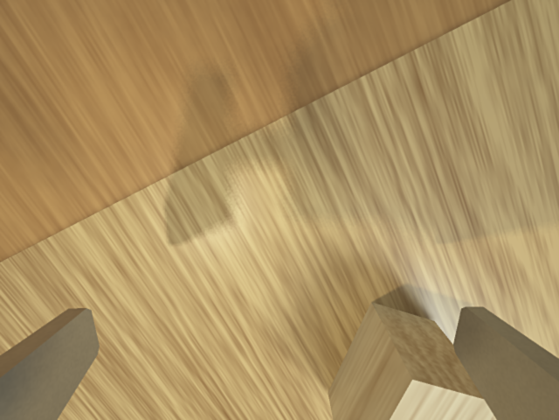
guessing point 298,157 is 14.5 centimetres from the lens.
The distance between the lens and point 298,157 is 11.5 centimetres.
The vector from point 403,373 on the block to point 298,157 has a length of 8.2 centimetres.
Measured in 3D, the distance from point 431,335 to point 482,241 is 4.5 centimetres.
